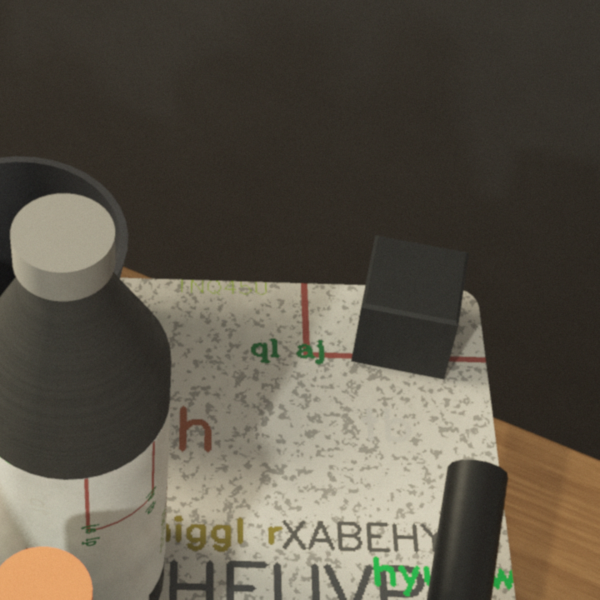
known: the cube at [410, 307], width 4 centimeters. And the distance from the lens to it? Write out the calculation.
Physical span = 4.0 cm (as stated)
Endpoints: (362, 298), (459, 316)
Span in pixels = √((459 − 362)² + (316 − 298)²) = 99 px
Focal length ≈ 1580 px
Depth = focal length × physical span / span in pixels = 1580 × 4.0 / 99 = 63.8 cm
